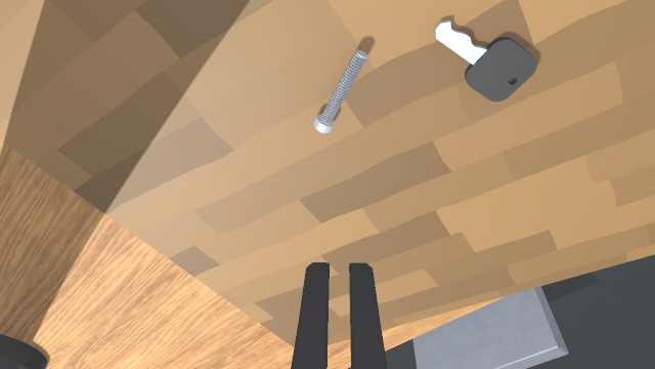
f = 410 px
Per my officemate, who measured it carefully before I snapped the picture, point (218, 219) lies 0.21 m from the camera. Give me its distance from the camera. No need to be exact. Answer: 0.21 m
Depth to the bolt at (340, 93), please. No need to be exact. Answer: 0.15 m
